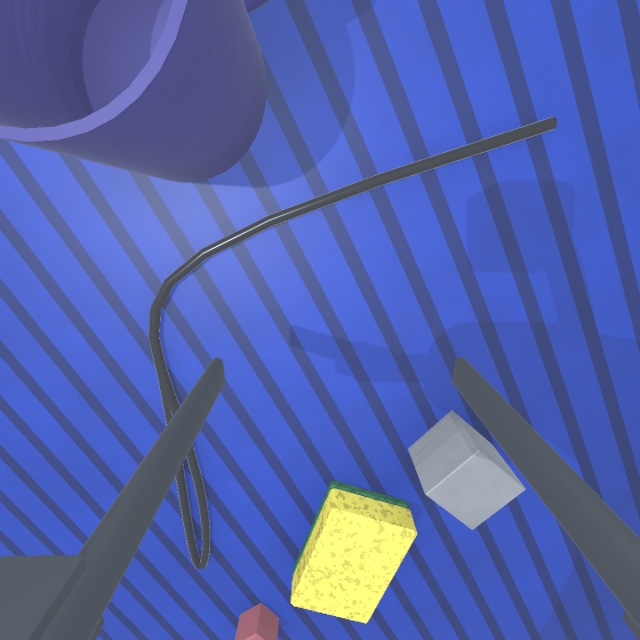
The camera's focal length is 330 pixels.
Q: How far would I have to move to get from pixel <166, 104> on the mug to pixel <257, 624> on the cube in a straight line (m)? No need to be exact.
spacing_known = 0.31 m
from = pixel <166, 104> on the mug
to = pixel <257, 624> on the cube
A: 0.31
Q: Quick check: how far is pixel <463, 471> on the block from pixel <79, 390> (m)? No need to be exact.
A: 0.22
